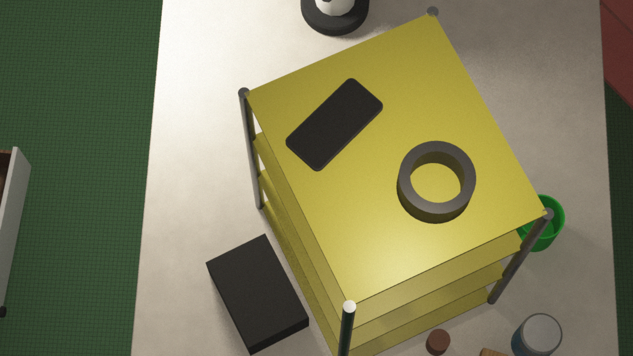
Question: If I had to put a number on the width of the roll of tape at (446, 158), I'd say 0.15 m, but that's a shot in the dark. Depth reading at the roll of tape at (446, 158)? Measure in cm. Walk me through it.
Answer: Actual span ≈ 10.6 cm
Opposite edges: (399, 173), (473, 191)
Apparent span = sqrt((473 - 399)^2 + (191 - 173)^2) = 76 px
Focal length ≈ 1120 px
Distance = focal length * actual span / apparent span = 1120 * 10.6 / 76 = 156.2 cm
